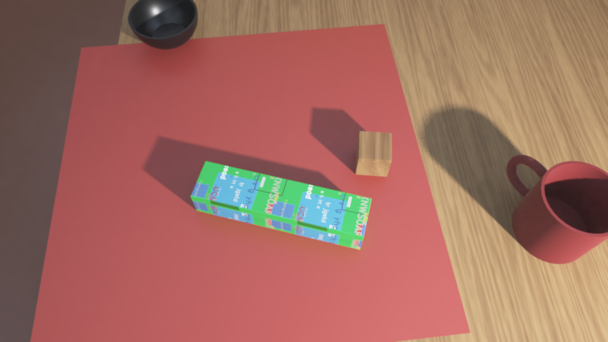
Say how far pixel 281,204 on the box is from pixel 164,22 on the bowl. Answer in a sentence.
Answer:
They're about 35 centimeters apart.
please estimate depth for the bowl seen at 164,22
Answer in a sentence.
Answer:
It's 66.7 centimeters away.
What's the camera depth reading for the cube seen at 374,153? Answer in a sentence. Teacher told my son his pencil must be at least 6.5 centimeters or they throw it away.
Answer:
It's roughly 52.1 centimeters from the lens.
